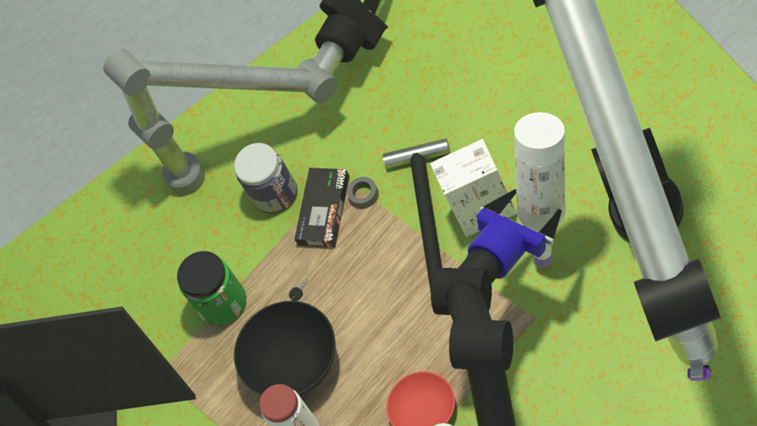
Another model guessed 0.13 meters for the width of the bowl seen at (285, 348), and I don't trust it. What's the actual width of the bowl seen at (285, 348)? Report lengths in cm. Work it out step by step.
Depth ≈ 419.0 cm
Opposite edges: (235, 346), (334, 349)
Size in the image = √((334 − 235)² + (349 − 346)²) = 99 px
Focal length ≈ 2580 px
Actual size = depth × size in the image / focal length = 419.0 × 99 / 2580 = 16.1 cm
